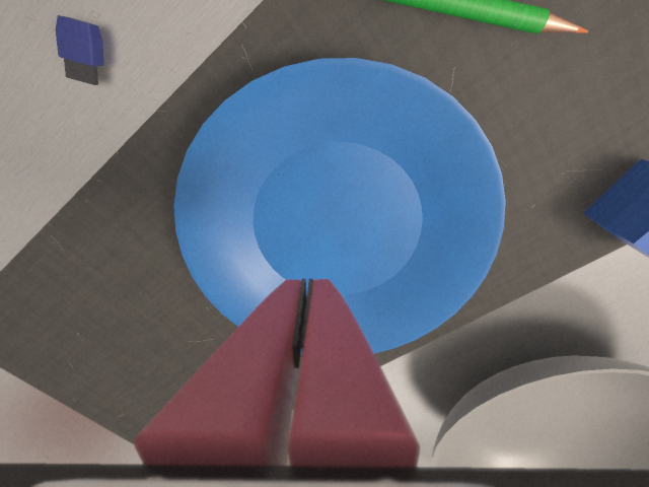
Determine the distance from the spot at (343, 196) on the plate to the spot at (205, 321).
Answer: They're about 14.2 cm apart.
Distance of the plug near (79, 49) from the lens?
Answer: It's roughly 15.6 cm from the lens.
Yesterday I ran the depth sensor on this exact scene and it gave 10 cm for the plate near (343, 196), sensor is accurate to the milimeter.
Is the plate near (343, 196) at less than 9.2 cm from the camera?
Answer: No.
